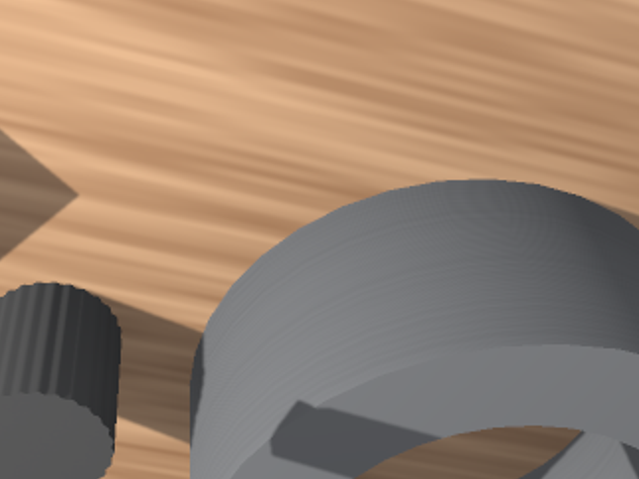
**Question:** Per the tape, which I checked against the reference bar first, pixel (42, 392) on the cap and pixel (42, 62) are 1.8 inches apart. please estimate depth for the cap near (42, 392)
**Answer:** approximately 5.9 inches

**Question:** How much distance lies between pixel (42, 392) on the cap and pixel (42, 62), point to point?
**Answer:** 1.8 inches

